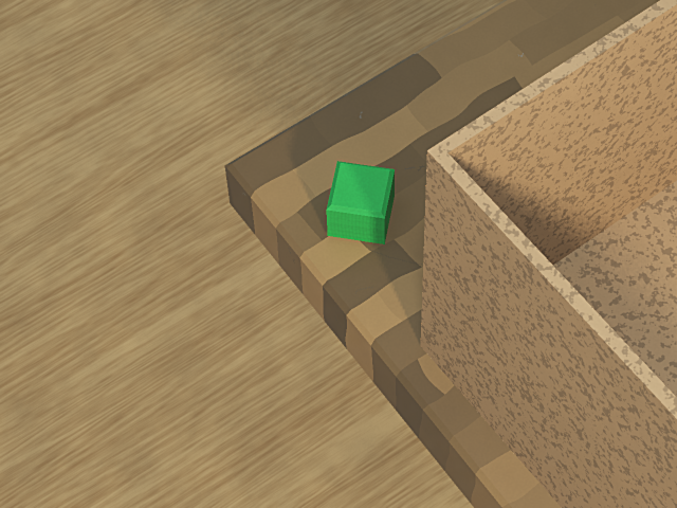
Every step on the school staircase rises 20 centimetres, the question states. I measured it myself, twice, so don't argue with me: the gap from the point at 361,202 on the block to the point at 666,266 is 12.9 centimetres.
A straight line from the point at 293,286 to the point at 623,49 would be 131.1 centimetres long.
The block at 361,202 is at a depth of 77.8 centimetres.
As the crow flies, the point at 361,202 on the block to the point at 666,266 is 12.9 centimetres.
